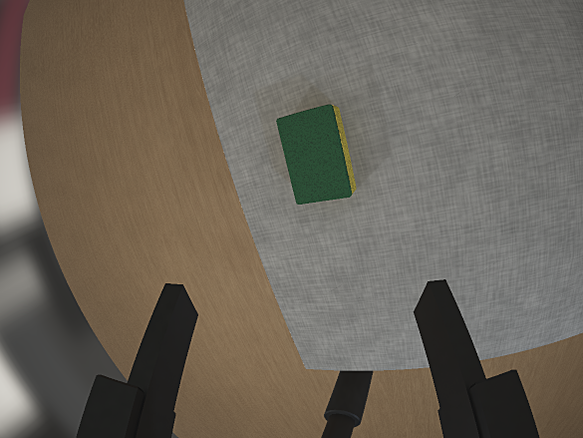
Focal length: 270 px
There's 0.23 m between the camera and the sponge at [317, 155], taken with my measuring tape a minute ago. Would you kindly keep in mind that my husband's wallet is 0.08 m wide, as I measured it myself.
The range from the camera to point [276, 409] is 1.32 m.
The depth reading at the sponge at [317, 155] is 0.23 m.
